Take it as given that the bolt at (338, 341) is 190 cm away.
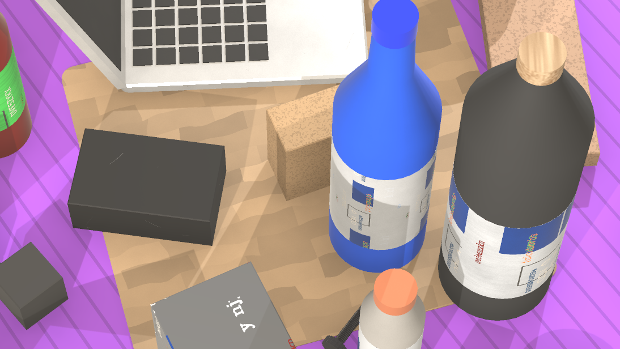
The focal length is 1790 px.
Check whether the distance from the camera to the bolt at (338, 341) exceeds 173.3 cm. Yes
